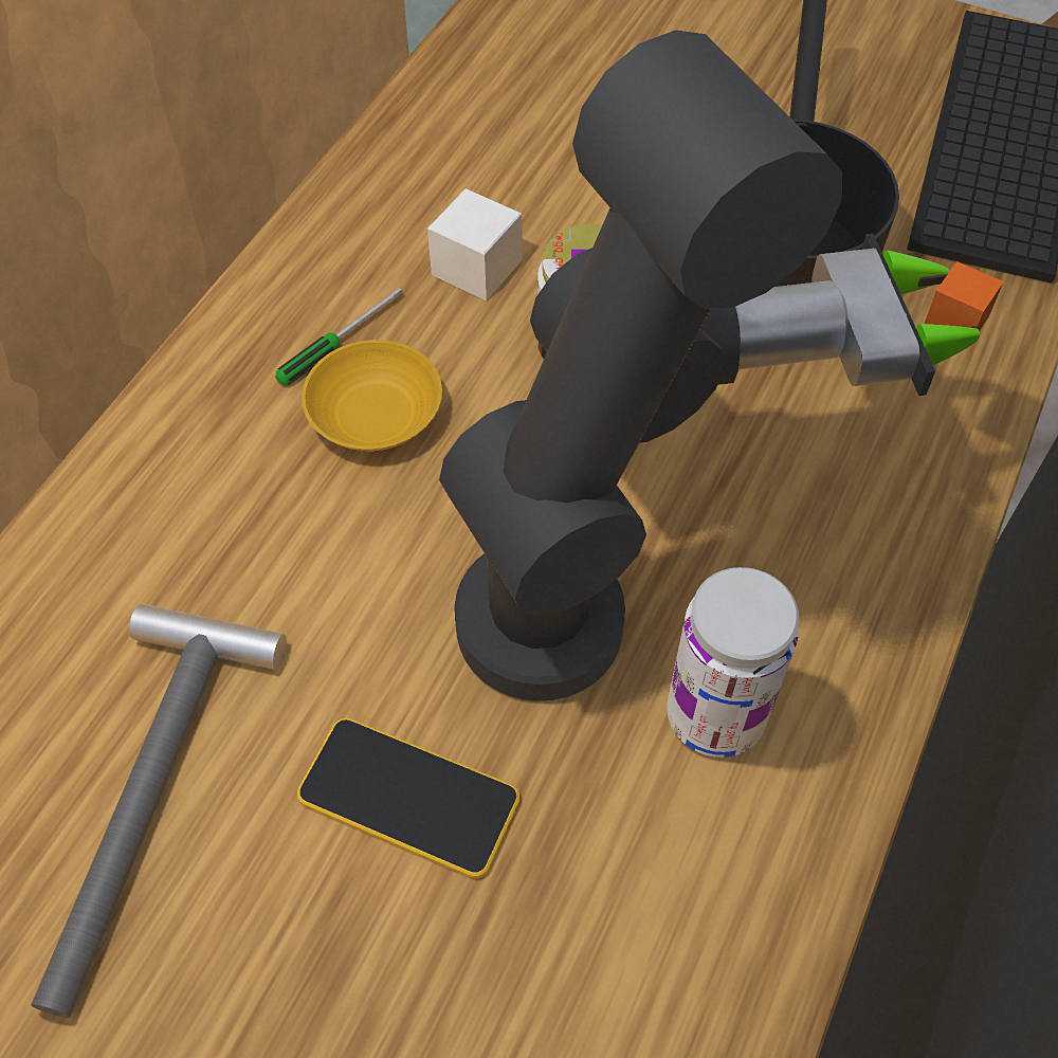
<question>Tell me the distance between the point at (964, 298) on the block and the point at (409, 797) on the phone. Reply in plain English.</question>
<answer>Straight line: 51.1 cm.</answer>
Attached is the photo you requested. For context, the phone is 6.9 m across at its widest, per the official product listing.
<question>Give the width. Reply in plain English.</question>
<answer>About 6.9 cm, going by the photo. Is 6.9 m a typo?</answer>
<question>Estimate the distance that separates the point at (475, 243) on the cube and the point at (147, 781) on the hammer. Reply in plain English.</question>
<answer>51.7 cm or so.</answer>
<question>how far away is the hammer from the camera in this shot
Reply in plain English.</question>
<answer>85.8 cm from the camera.</answer>
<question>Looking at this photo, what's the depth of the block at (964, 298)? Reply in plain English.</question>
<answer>About 87.8 cm.</answer>
